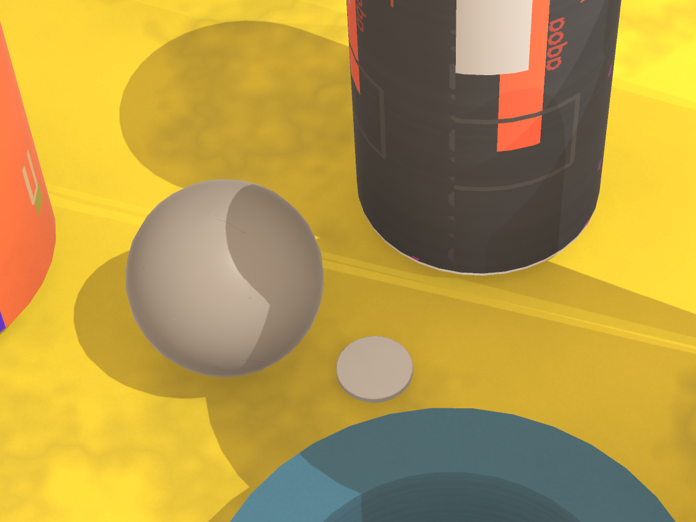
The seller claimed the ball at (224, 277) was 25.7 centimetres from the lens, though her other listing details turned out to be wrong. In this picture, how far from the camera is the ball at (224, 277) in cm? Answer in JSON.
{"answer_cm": 39.1}
